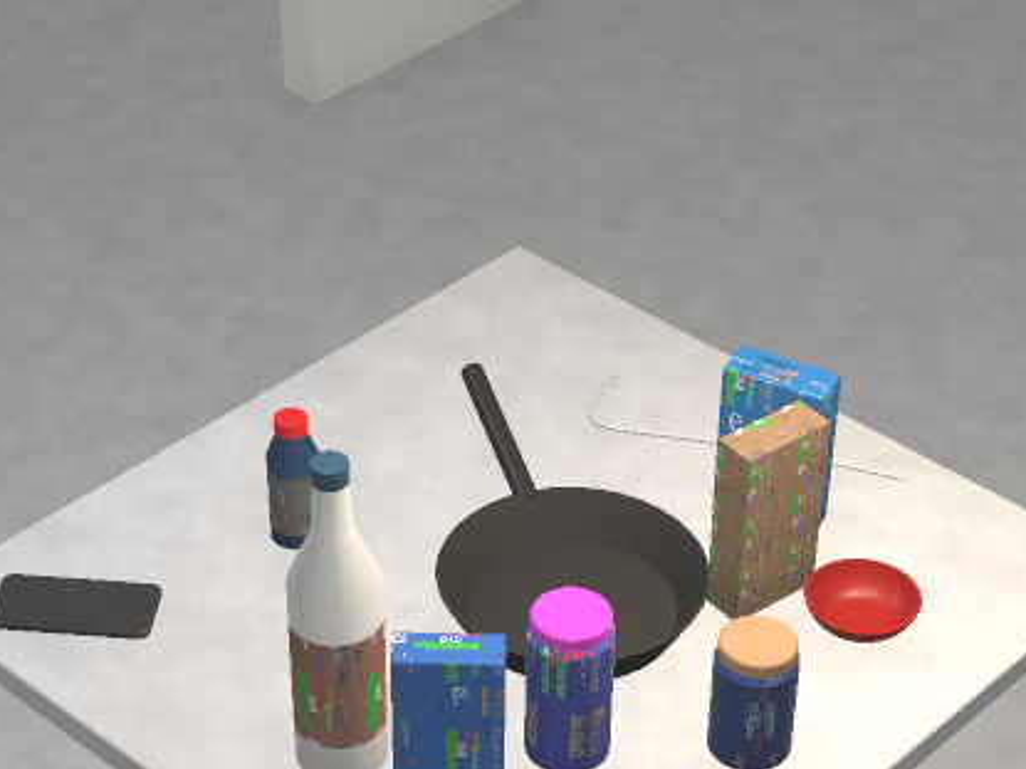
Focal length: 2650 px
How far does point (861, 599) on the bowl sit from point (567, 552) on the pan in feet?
approx. 0.9 ft
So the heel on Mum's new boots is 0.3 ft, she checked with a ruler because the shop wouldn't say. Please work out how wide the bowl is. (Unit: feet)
approx. 0.3 ft
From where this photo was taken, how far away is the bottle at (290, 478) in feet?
approx. 7.7 ft
